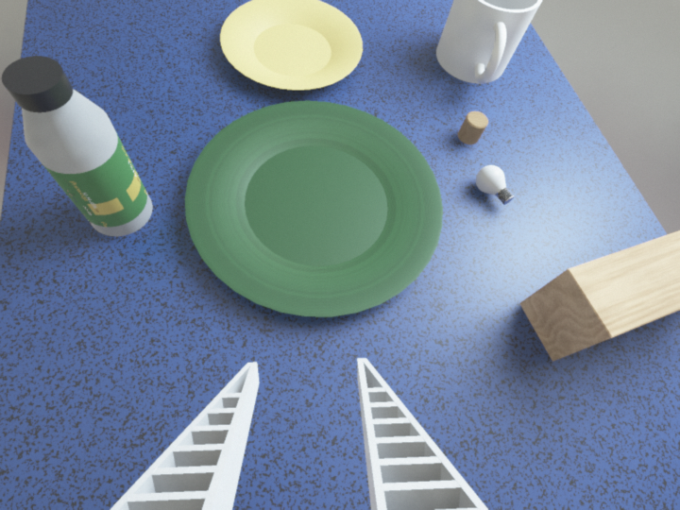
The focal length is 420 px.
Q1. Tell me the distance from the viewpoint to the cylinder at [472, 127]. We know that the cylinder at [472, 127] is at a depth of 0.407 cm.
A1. It looks closer to 0.407 meters, so I'd double-check that 0.407 cm.

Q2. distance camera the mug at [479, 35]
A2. 0.423 meters.

